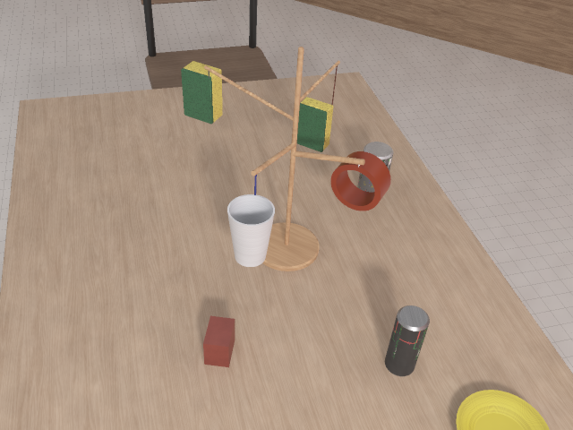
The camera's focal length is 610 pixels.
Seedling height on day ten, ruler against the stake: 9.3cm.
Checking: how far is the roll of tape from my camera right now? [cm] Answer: Close to 114.8cm.
